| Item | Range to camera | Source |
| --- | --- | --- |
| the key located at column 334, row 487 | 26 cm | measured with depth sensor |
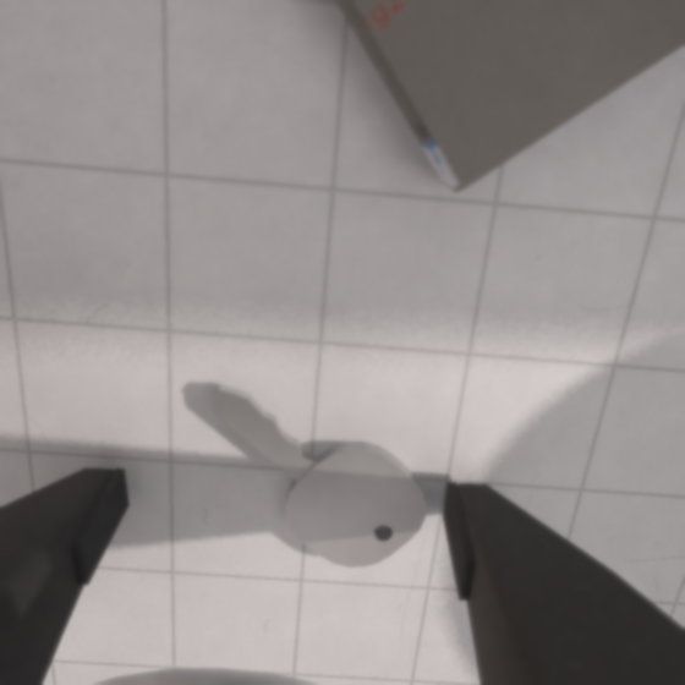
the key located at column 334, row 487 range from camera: 26 cm
